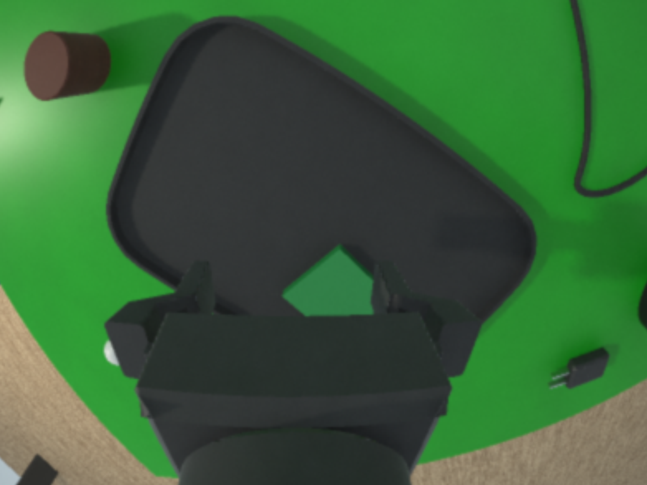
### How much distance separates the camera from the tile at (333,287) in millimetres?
approx. 221 mm

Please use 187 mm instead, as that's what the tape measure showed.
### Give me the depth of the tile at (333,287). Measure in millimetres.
187 mm

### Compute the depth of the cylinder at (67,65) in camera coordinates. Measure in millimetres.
approx. 116 mm

